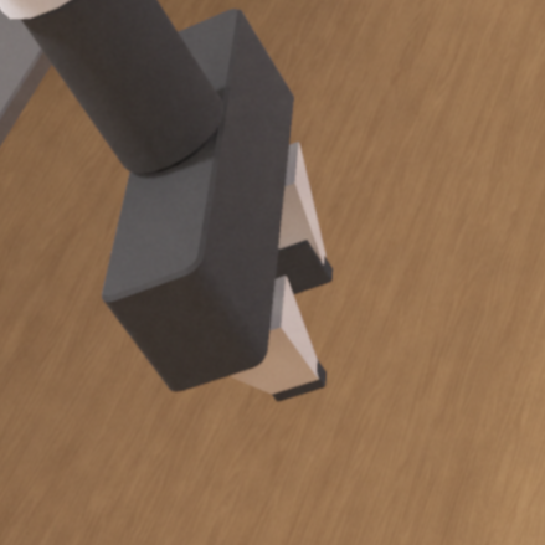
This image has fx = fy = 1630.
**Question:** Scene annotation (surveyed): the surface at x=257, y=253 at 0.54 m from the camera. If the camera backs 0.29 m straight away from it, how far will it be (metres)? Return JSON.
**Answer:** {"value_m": 0.83}

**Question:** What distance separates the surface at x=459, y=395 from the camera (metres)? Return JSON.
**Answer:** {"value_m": 1.89}

